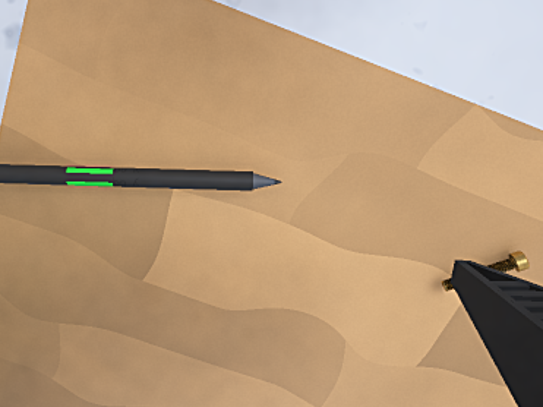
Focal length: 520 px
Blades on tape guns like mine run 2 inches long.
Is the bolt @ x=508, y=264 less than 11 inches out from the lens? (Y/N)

Y

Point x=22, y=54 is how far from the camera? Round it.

roughly 7 inches

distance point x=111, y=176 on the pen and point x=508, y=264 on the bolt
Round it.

roughly 6 inches

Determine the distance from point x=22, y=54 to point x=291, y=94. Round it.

roughly 4 inches

